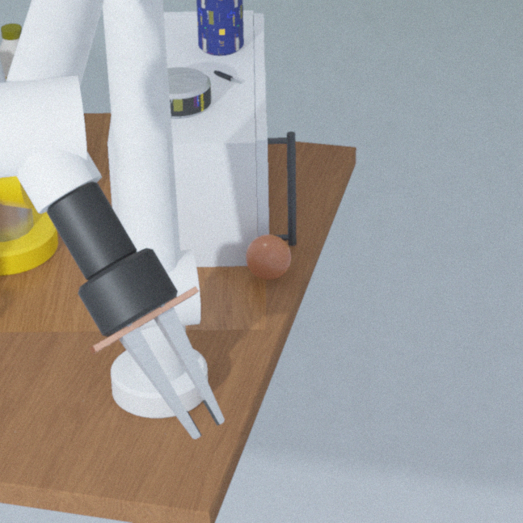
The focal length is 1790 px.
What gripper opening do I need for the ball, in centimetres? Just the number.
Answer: 6
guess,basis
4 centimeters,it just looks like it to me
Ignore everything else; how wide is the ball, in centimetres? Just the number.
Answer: 6
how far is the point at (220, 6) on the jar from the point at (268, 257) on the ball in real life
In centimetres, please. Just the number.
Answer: 36
